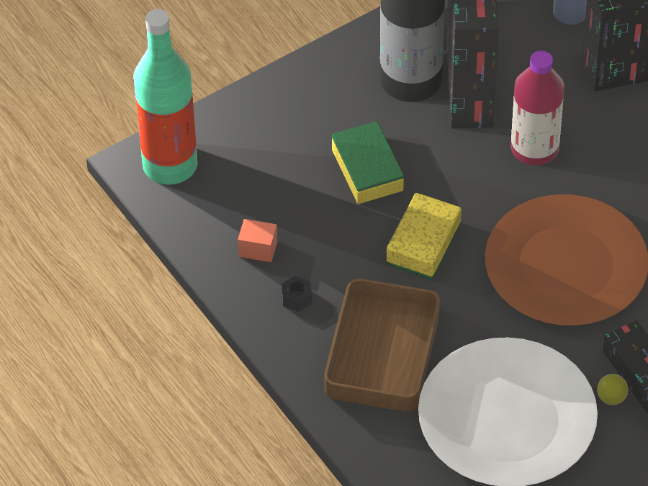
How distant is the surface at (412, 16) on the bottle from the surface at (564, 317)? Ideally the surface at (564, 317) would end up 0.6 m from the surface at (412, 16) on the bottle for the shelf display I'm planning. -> About 0.46 m
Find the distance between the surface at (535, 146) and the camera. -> About 3.85 m
